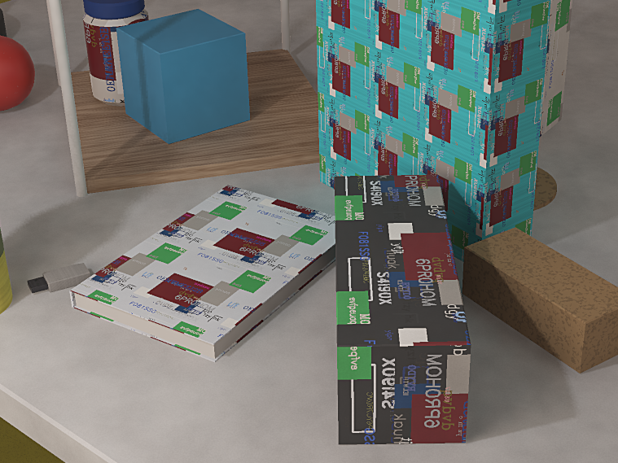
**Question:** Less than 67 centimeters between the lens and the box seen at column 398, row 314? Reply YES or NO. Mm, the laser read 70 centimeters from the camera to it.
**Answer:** NO

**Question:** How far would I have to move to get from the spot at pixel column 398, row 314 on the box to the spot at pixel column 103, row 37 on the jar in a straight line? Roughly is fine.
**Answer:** 54 centimeters

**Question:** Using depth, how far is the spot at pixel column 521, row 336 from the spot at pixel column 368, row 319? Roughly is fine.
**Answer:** 16 centimeters

